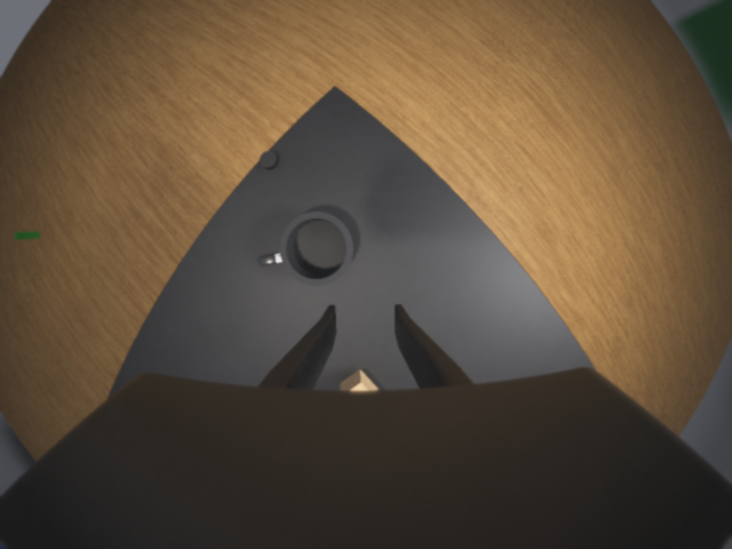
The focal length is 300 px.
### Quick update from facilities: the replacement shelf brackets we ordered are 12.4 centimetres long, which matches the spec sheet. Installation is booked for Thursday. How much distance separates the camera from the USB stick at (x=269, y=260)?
40 centimetres

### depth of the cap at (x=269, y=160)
37.6 centimetres

